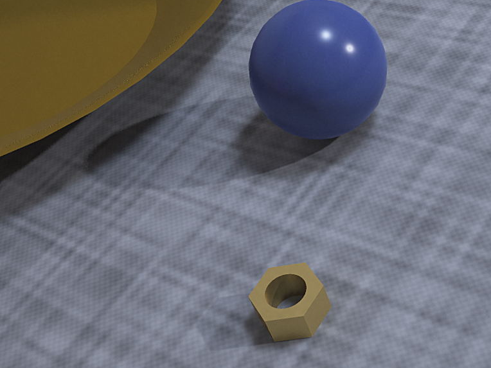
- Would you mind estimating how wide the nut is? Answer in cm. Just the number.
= 1.7
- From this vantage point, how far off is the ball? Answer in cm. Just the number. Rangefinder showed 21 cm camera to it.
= 21
